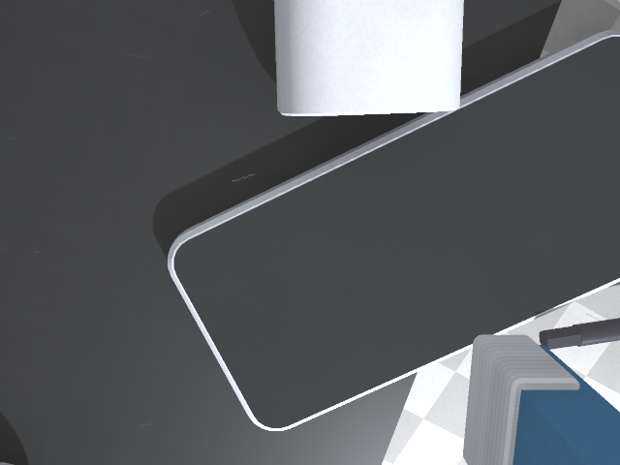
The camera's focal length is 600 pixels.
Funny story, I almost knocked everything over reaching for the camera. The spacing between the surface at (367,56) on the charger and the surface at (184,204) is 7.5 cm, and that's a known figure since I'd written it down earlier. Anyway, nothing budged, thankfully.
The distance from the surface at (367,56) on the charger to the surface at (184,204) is 7.5 cm.
